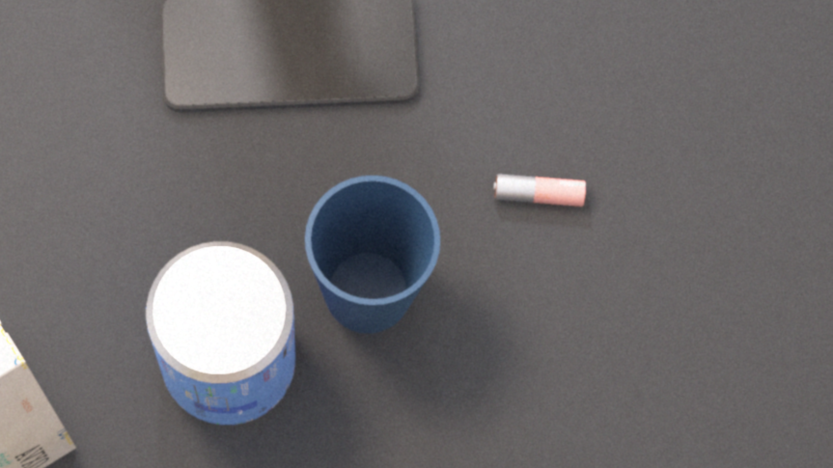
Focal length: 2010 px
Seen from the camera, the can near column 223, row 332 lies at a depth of 1003 mm.
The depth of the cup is 1122 mm.
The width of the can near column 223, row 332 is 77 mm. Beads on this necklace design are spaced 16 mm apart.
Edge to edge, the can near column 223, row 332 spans 77 mm.
